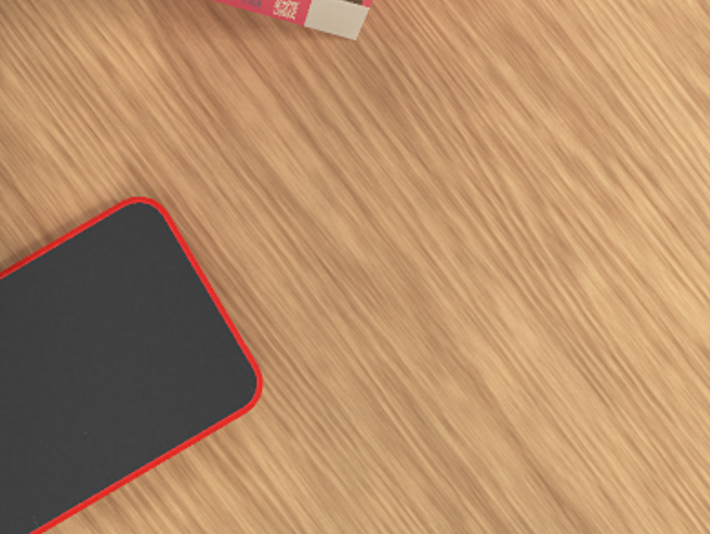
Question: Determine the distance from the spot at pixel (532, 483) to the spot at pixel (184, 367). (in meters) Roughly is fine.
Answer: roughly 0.1 meters

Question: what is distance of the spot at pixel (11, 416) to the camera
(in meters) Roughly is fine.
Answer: roughly 1.3 meters

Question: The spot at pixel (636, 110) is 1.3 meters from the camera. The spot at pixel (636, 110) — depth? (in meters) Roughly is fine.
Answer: 1.3 meters

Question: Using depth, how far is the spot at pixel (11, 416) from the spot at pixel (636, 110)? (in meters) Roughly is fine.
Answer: roughly 0.2 meters

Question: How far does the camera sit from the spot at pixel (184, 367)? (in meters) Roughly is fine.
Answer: roughly 1.3 meters

